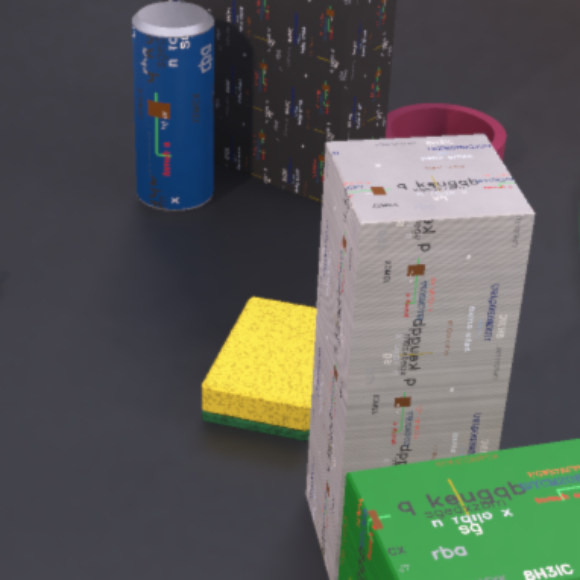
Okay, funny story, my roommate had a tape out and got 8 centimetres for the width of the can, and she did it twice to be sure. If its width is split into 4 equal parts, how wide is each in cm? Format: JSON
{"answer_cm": 2}
